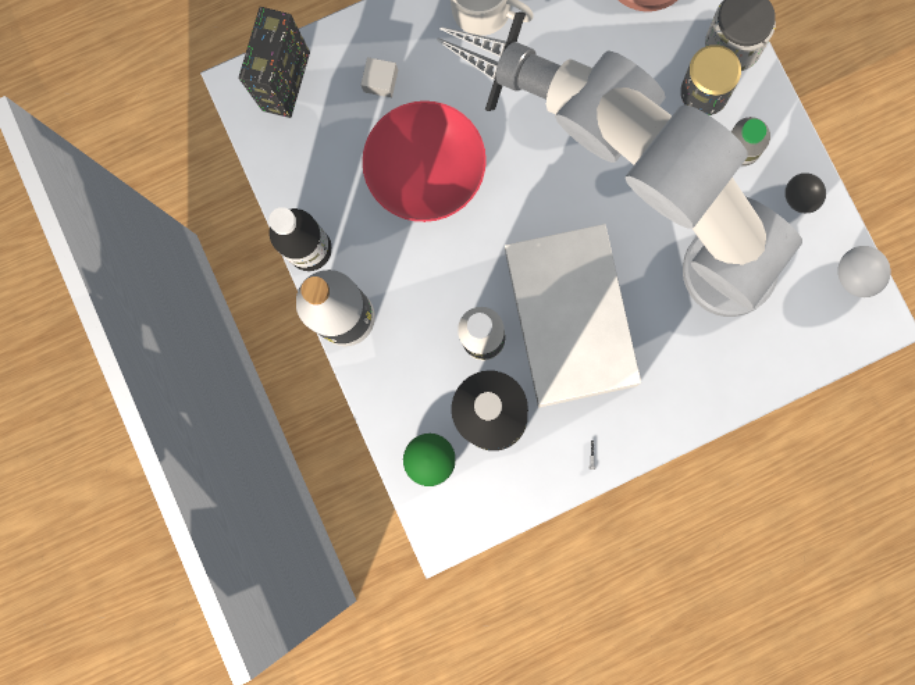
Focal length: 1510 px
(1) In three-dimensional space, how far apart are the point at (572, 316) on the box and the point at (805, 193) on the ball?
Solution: 35 centimetres
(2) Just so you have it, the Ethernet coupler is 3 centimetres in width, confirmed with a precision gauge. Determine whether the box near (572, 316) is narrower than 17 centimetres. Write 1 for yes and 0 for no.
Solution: 1
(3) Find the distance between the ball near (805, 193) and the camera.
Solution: 196 centimetres
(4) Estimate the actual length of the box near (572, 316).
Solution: 20 centimetres
